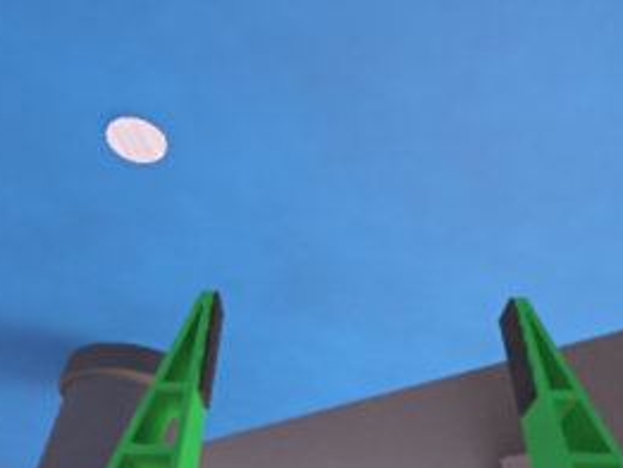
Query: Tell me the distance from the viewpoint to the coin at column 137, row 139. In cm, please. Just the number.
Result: 22.4
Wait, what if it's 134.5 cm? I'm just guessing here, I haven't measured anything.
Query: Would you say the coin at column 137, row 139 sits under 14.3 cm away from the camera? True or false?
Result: false
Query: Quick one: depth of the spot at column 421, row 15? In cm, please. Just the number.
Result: 17.6
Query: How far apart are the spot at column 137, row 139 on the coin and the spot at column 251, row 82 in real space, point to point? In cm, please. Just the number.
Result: 5.6
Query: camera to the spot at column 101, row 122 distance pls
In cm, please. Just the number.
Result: 22.1
